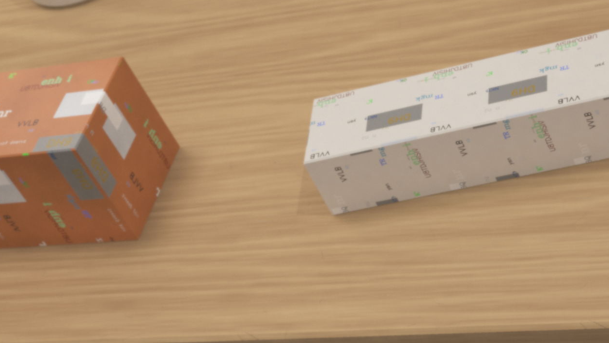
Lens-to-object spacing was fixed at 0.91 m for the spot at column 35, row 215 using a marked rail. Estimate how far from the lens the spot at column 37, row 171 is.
0.876 m
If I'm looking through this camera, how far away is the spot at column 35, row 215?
0.91 m
